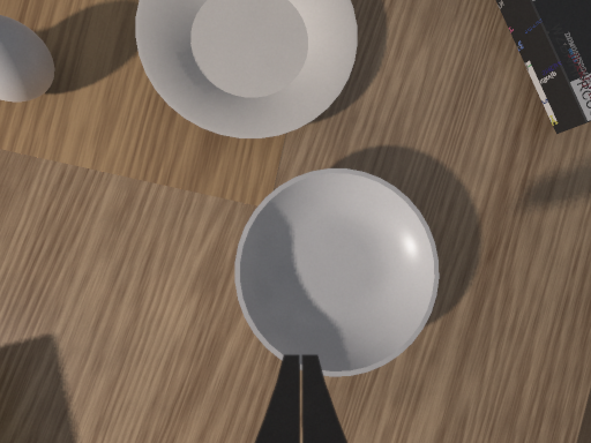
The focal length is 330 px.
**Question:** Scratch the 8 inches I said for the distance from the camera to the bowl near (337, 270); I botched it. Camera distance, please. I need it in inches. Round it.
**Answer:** Approximately 9 inches.

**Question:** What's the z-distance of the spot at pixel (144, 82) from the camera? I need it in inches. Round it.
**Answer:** It's roughly 9 inches from the lens.

